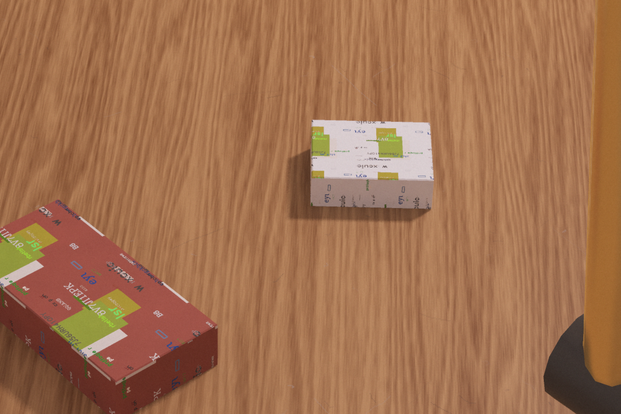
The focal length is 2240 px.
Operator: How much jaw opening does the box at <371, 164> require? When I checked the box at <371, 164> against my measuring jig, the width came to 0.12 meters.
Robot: That's given as 0.12 meters.
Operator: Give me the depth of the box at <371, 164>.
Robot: The depth is 2.21 meters.
